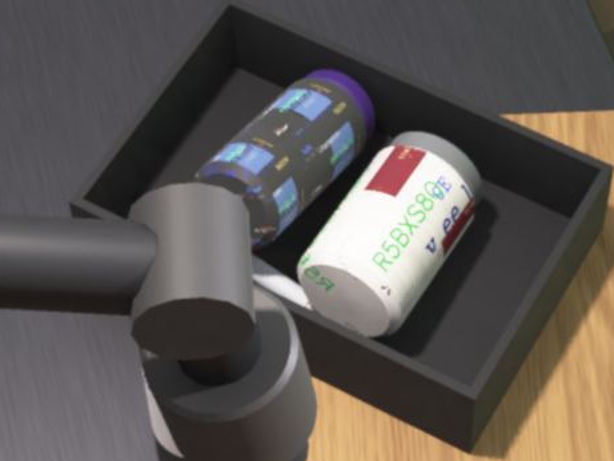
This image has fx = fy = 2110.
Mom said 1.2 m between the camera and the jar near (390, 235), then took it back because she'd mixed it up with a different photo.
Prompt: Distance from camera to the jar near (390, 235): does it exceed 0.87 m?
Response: yep

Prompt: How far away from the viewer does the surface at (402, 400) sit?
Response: 1.35 m

